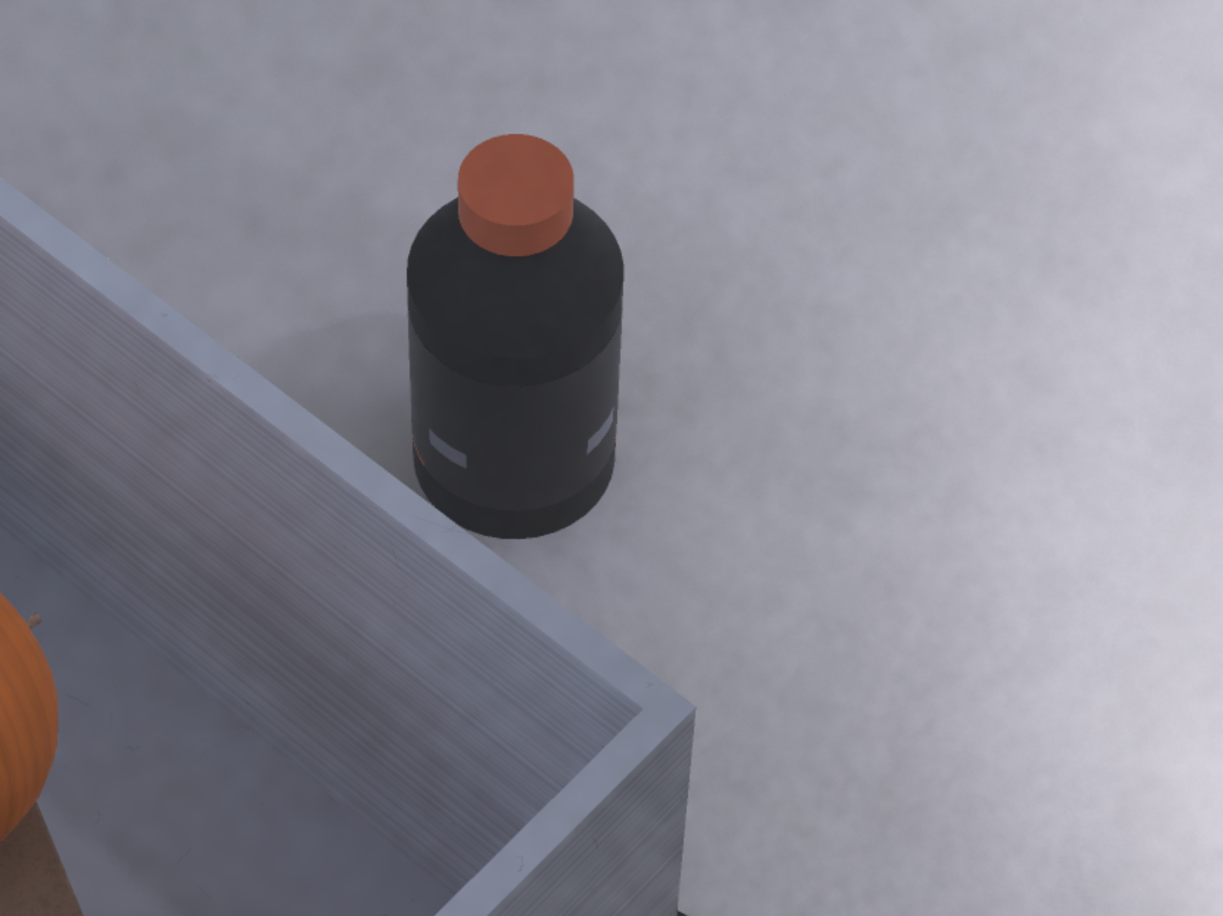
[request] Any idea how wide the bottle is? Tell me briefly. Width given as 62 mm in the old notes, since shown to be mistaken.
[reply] Somewhere near 57 mm.
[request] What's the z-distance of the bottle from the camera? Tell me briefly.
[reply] 941 mm or so.
